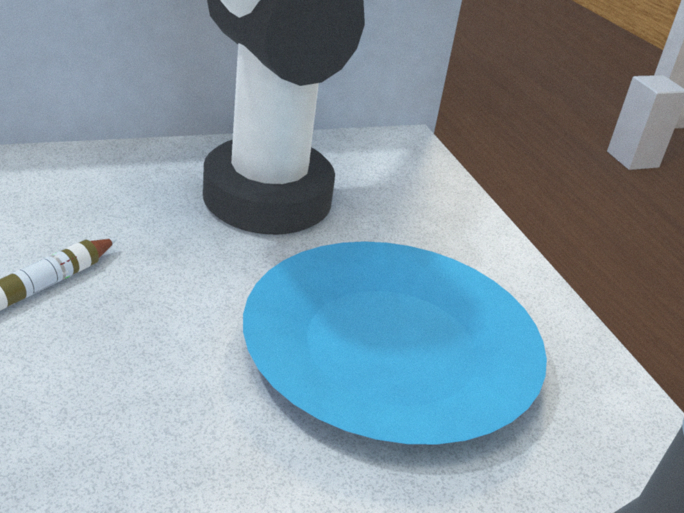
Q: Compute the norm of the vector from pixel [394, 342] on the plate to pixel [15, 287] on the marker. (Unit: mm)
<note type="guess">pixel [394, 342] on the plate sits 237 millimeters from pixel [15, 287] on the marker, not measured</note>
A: 249
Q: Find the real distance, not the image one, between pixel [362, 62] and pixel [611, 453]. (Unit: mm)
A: 433
